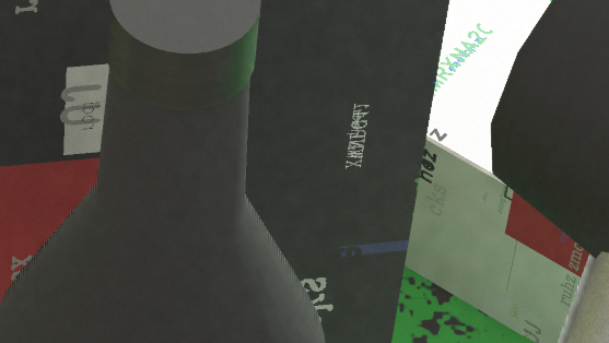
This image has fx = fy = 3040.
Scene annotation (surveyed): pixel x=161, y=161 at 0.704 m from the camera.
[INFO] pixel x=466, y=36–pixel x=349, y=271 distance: 0.17 m
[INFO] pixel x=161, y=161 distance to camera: 0.704 m
